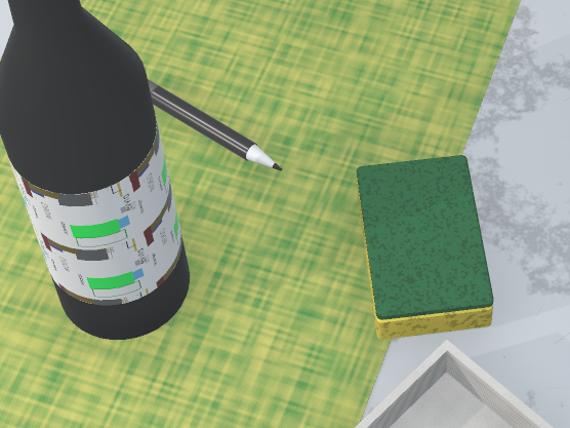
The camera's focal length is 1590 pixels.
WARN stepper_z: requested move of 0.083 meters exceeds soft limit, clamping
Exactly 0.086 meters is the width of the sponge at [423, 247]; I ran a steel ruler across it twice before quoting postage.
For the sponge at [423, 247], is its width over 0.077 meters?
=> yes
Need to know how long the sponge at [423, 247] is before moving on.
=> 0.136 meters
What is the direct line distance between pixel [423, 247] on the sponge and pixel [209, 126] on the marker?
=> 0.214 meters
